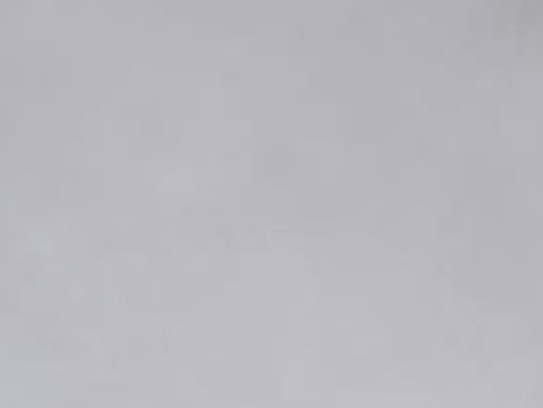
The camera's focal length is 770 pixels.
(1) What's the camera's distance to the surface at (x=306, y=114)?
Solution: About 21.8 cm from the camera.
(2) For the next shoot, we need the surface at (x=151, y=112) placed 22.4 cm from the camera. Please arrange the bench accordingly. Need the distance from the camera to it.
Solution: 21.7 cm, roughly.
